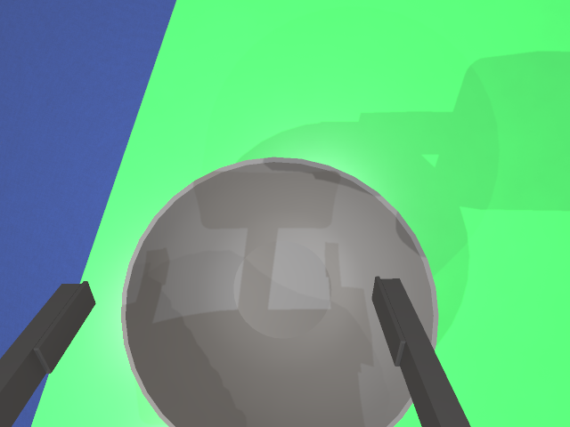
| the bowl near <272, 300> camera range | 27.6 centimetres |
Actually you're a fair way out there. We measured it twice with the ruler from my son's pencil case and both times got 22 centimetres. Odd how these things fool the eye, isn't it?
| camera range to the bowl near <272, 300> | 22 centimetres |
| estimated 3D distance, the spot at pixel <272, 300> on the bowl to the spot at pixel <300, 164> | 9.9 centimetres |
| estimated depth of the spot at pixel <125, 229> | 22.7 centimetres |
